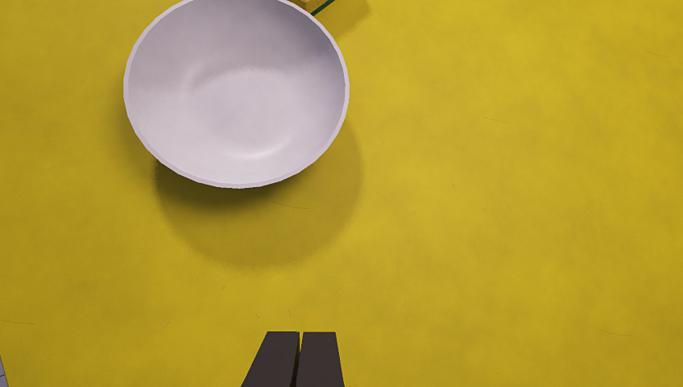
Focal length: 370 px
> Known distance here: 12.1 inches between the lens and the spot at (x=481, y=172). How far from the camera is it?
The camera is 12.1 inches from the spot at (x=481, y=172).
